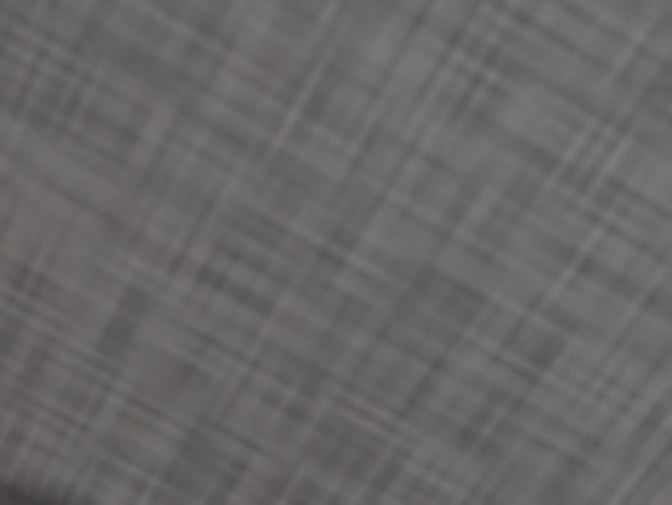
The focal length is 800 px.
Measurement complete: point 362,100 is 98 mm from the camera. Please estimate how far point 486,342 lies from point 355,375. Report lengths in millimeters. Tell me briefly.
I get 18 mm.

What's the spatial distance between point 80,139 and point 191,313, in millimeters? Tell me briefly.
27 mm

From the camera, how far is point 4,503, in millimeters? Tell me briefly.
115 mm from the camera.

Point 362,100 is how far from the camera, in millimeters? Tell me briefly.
Depth: 98 mm.

